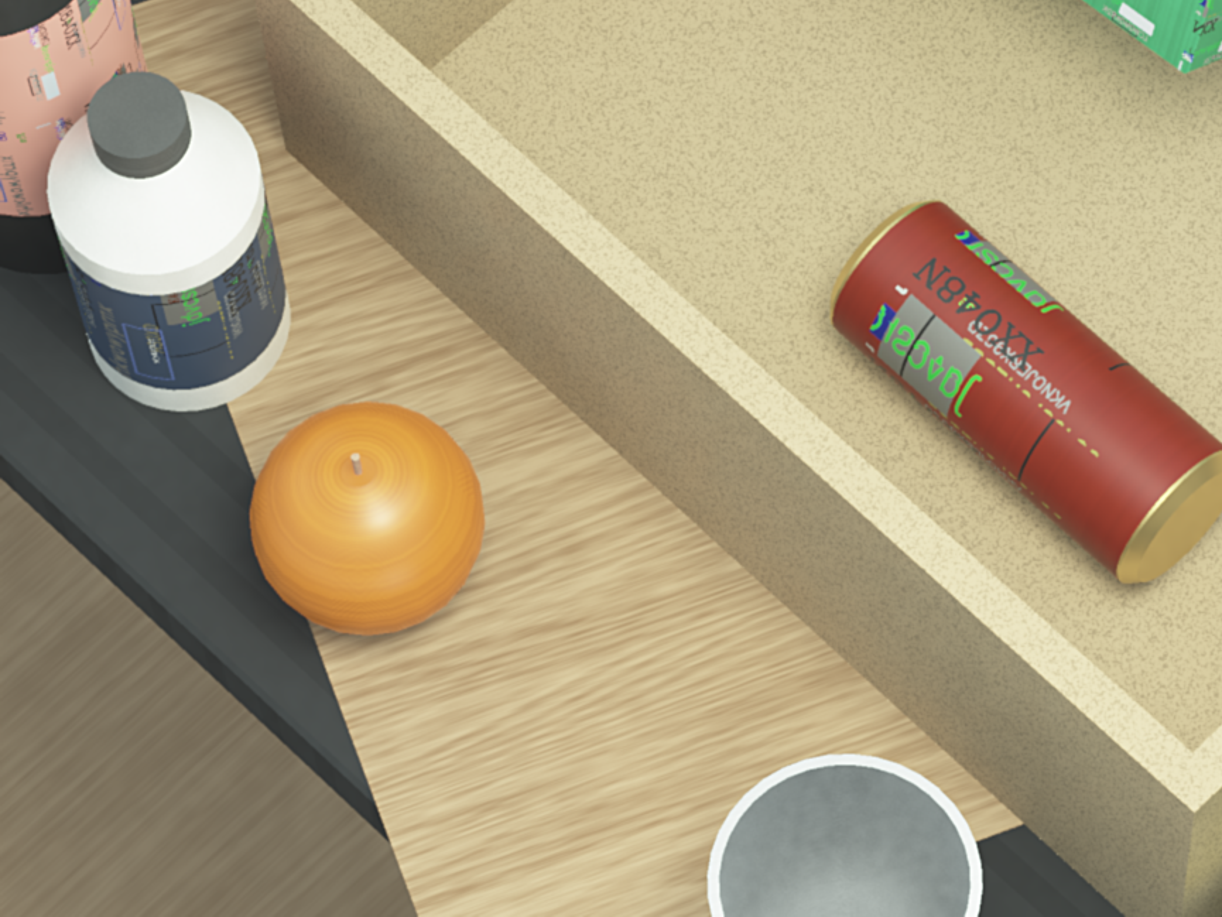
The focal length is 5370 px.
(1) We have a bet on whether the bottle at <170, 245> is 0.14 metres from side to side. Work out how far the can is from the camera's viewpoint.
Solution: About 1.66 metres
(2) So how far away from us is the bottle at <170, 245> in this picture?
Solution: About 1.63 metres
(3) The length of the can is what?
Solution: About 0.14 metres
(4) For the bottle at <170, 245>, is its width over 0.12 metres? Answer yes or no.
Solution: No
